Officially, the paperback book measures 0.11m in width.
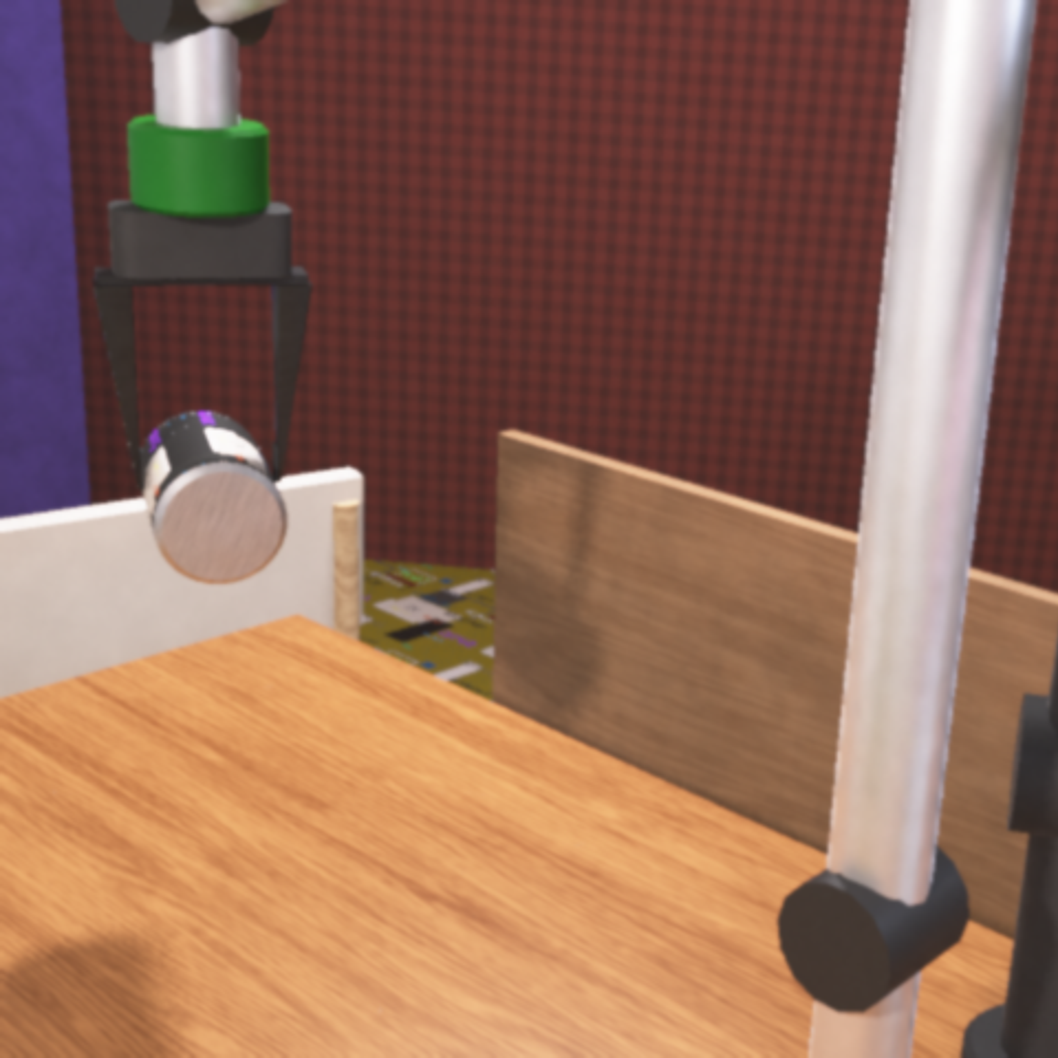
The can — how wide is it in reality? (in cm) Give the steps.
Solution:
Depth ≈ 89.3 cm
Endpoints: (153, 526), (267, 469)
Apparent size = √((267 - 153)² + (526 - 469)²) = 127 px
Focal length ≈ 1580 px
Physical size = depth · apparent size / focal length = 89.3 · 127 / 1580 = 7.2 cm
